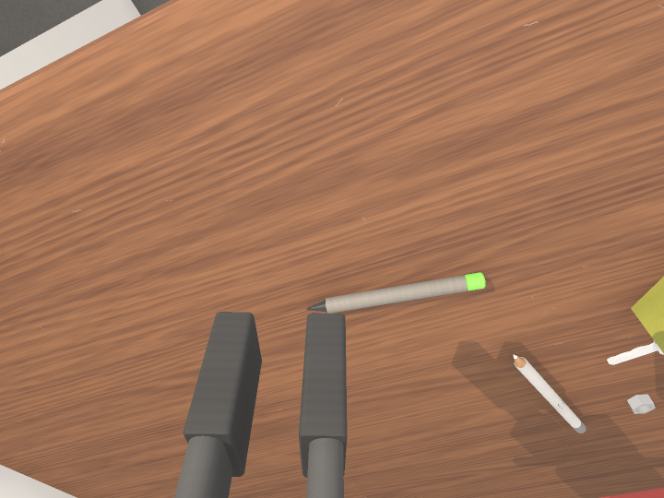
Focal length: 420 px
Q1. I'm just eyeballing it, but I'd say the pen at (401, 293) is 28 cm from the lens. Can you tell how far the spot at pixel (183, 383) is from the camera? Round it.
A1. 32 cm or so.

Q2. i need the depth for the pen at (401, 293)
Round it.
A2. Its depth is about 25 cm.

